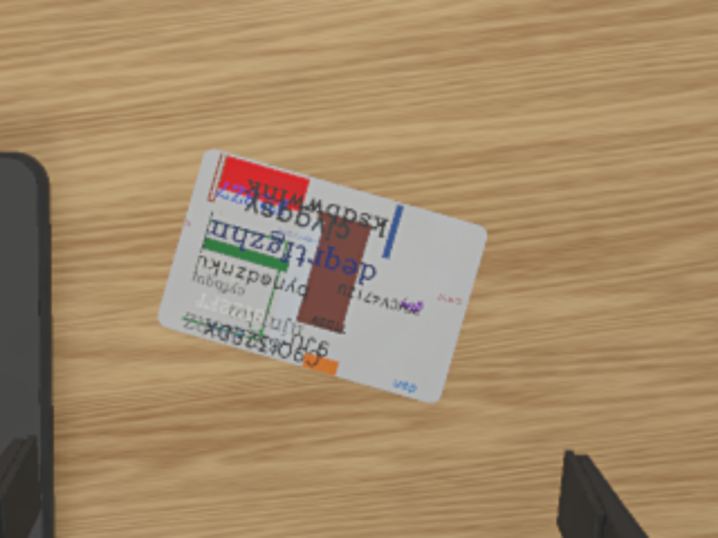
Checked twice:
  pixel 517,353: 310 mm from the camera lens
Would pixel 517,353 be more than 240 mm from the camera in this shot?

yes

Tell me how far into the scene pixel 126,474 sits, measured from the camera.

305 mm

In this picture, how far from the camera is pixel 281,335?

302 mm

